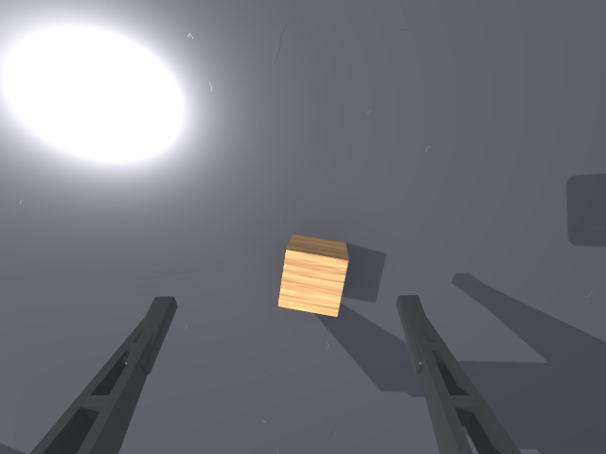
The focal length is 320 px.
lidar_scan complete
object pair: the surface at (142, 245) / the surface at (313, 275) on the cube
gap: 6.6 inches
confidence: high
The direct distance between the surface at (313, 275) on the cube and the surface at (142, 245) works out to 6.6 inches.
